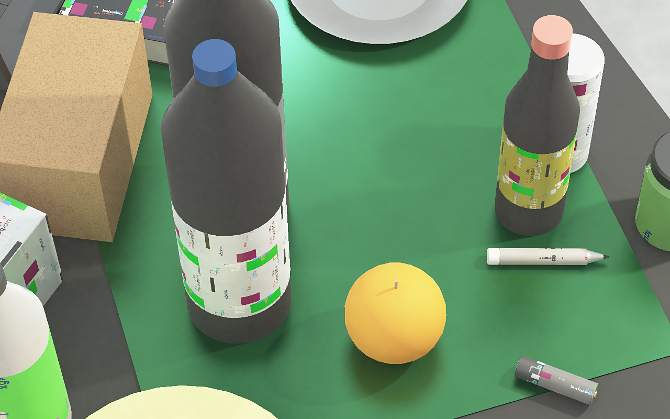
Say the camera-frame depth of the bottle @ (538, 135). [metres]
1.39 metres
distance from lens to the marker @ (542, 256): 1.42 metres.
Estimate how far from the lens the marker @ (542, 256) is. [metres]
1.42 metres
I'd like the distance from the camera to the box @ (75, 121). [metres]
1.4 metres
